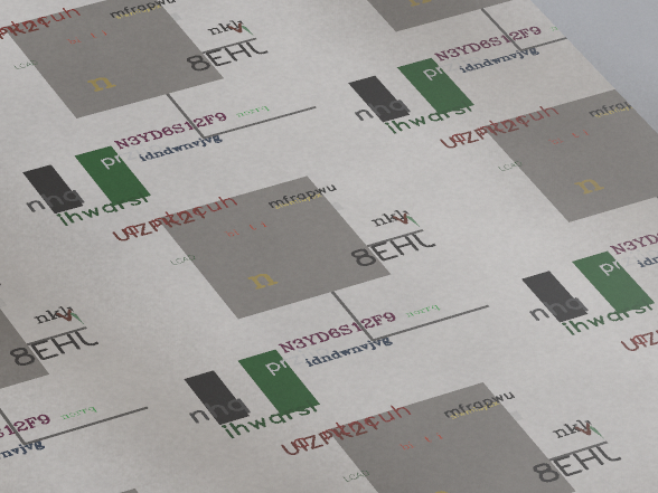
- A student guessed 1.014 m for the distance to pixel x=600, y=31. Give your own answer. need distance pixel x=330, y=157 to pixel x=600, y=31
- About 0.063 m.
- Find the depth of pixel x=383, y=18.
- It's 0.729 m away.
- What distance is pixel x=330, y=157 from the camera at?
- 0.701 m.
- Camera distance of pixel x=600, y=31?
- I'd estimate 0.746 m.
